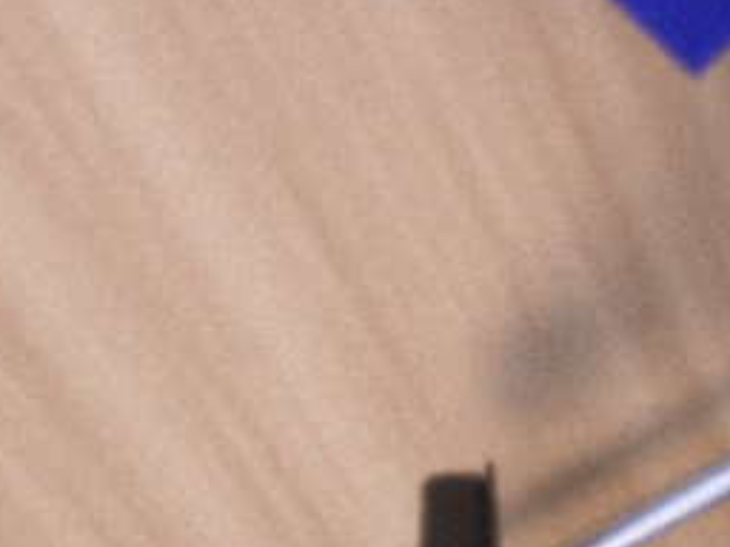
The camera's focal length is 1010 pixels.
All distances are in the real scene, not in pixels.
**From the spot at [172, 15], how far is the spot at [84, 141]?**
1.4 centimetres.

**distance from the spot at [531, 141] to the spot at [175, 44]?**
3.1 centimetres.

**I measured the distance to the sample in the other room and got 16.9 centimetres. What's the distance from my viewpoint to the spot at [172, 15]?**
8.2 centimetres.

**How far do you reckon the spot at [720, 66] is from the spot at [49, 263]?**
6.2 centimetres.

